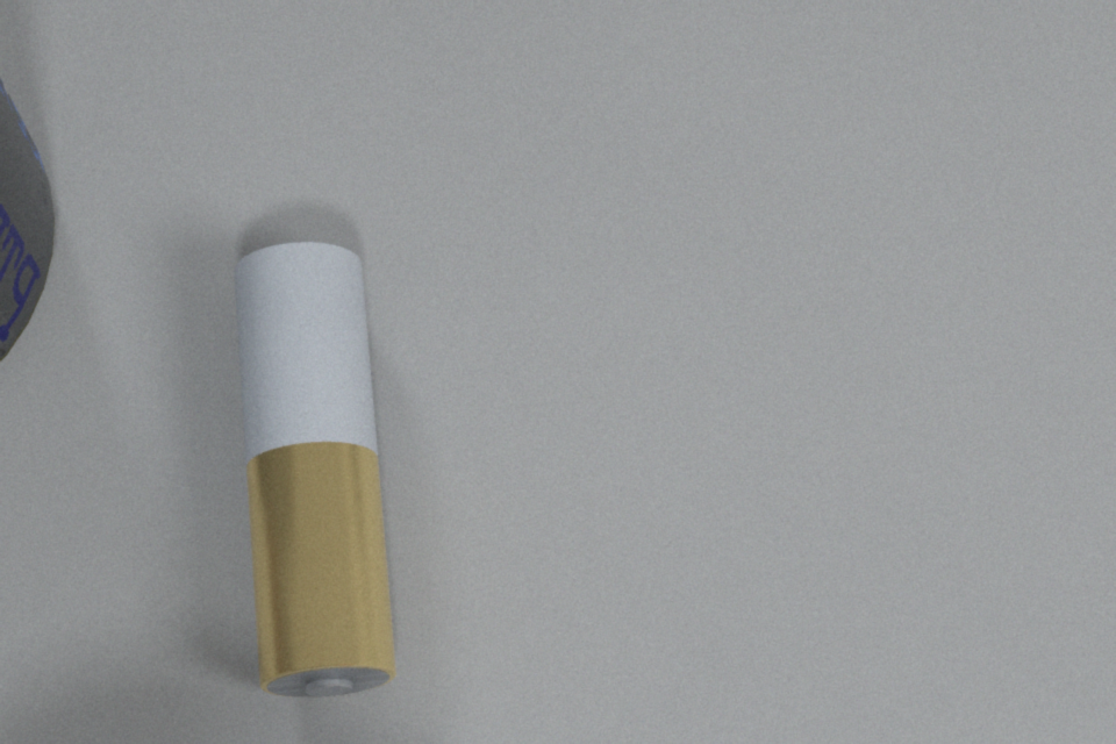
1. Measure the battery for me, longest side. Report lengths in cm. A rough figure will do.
7cm
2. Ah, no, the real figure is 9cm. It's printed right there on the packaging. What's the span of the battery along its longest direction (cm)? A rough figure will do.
9cm
